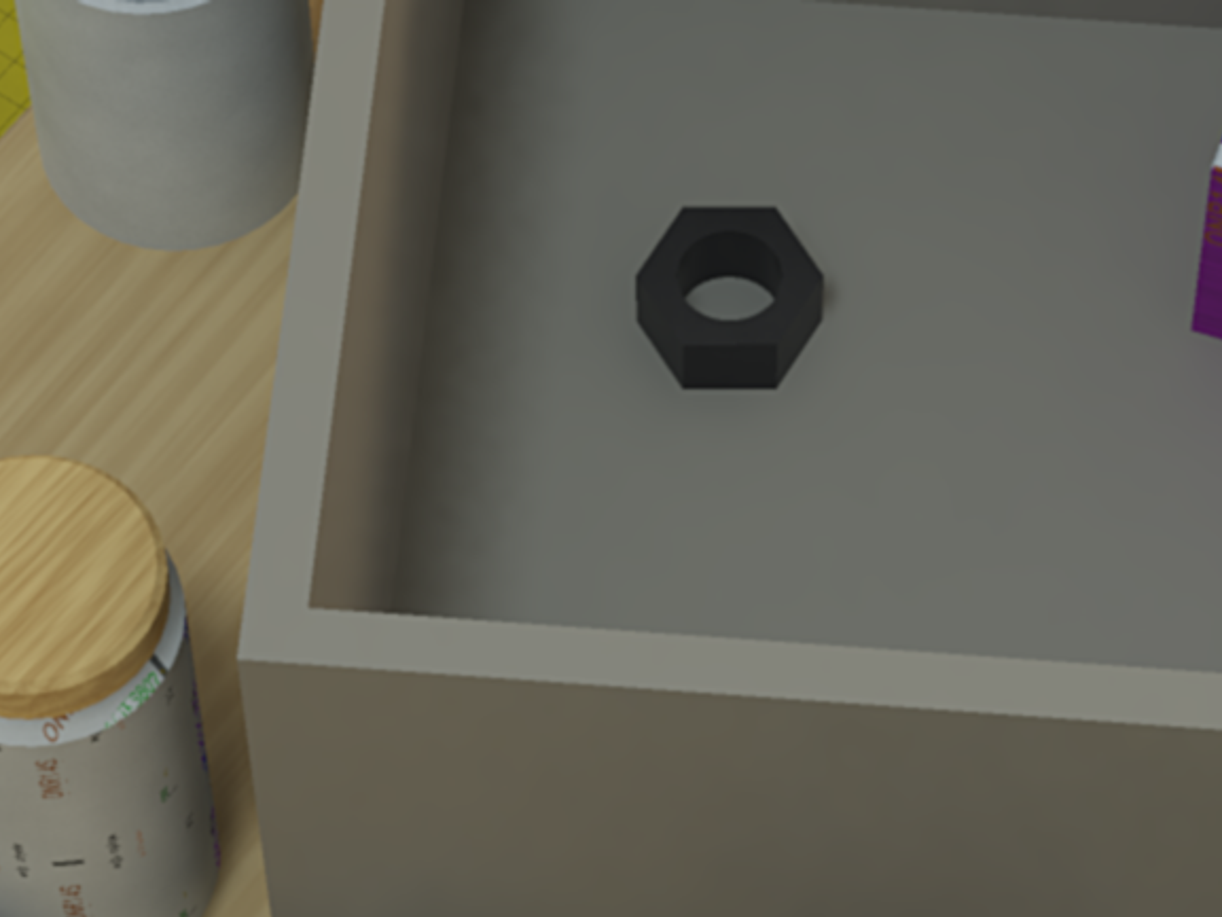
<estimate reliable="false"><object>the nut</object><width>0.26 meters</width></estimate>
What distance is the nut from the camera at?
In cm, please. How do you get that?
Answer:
Actual size ≈ 4.4 cm
Endpoints: (636, 298), (822, 298)
Size in the image = 822 − 636 = 186 px
Focal length ≈ 6430 px
Depth = focal length × actual size ÷ size in the image = 6430 × 4.4 ÷ 186 = 152.1 cm
